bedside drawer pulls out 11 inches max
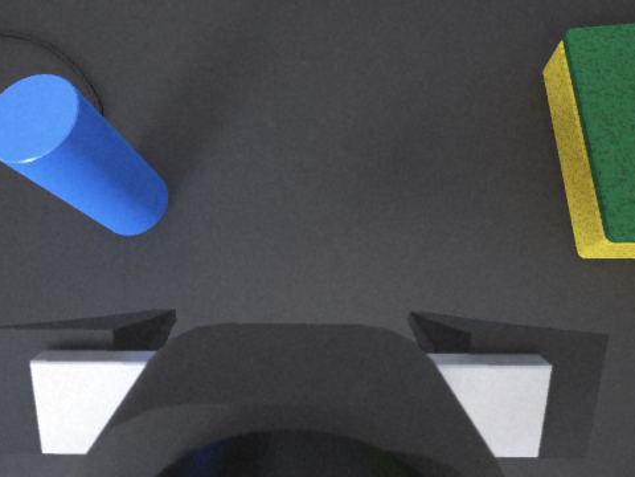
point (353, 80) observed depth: 10.3 inches
